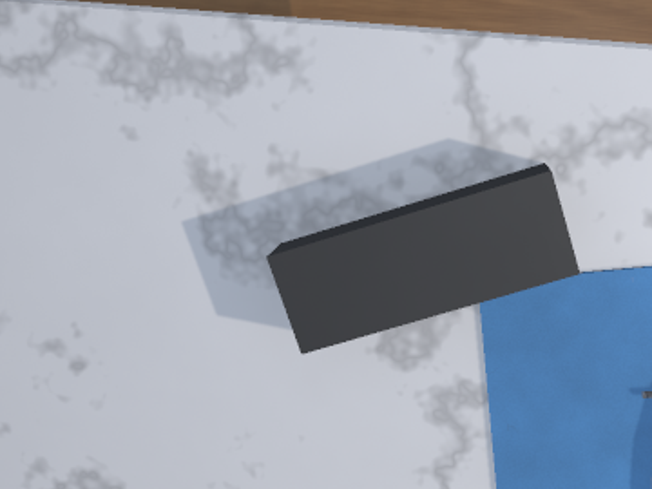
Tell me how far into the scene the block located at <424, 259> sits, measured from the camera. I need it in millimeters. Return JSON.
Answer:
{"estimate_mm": 311}
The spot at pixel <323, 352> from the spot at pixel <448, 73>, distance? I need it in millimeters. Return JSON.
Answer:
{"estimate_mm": 121}
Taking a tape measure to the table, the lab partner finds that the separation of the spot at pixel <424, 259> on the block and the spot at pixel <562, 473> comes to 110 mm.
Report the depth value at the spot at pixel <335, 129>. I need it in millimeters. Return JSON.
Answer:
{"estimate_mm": 322}
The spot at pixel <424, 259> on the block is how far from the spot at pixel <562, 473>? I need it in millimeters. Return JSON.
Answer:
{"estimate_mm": 110}
